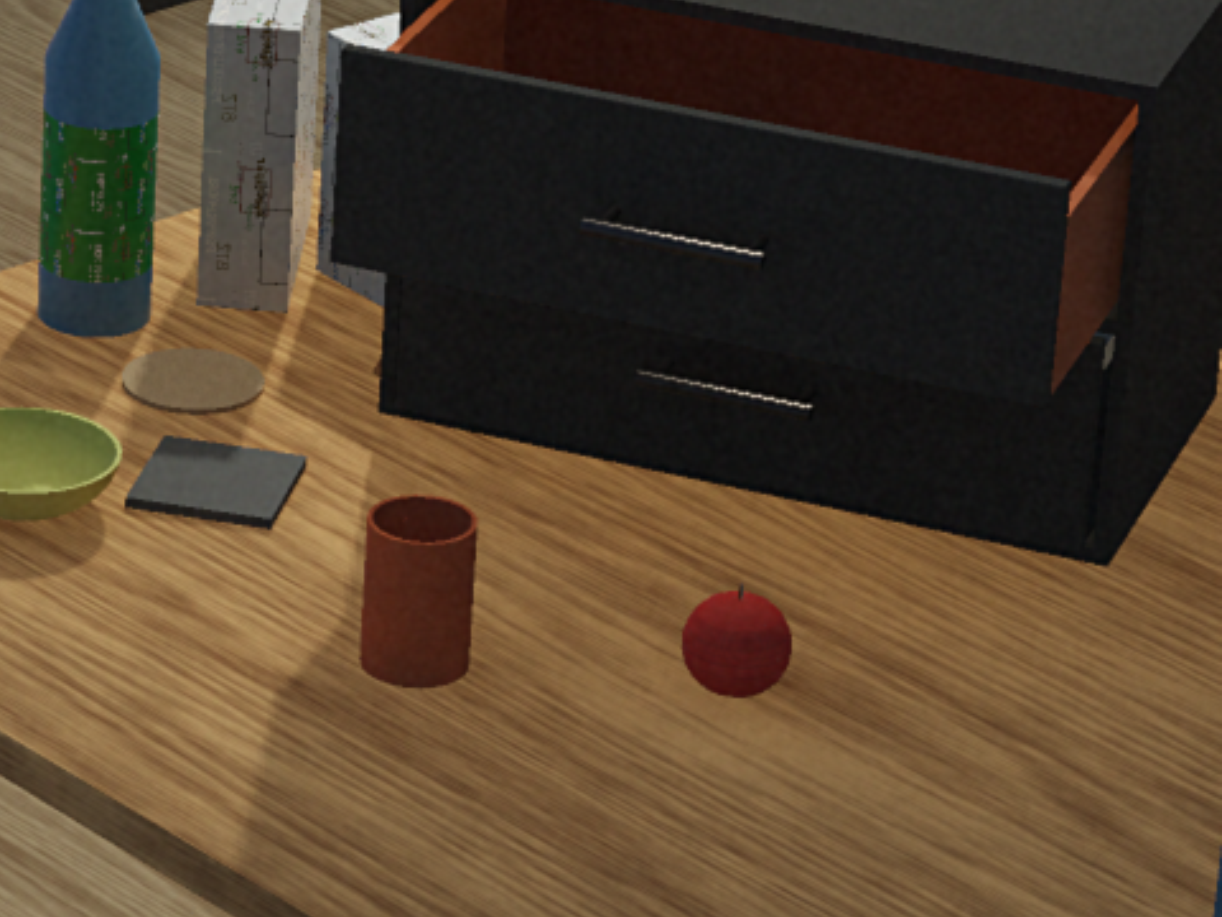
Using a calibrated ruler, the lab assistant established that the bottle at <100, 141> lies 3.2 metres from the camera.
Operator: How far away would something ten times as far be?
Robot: 32 metres.
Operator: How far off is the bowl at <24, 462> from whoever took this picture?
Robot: 3.09 metres.
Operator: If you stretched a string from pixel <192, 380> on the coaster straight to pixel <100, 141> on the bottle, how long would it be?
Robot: 0.13 metres.
